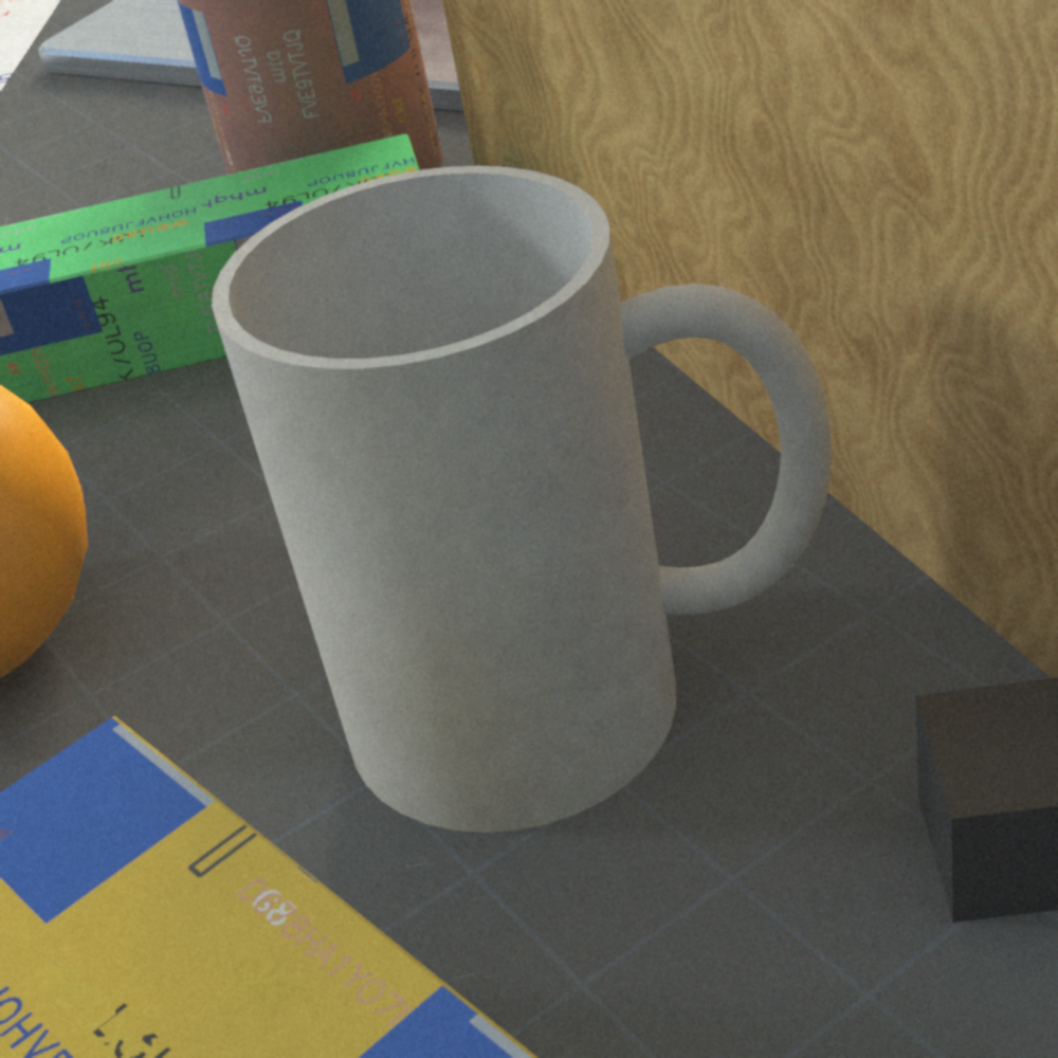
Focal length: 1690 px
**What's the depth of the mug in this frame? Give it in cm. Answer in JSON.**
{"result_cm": 29.1}

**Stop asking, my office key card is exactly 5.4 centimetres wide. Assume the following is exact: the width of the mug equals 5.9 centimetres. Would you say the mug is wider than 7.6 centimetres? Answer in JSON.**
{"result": false}

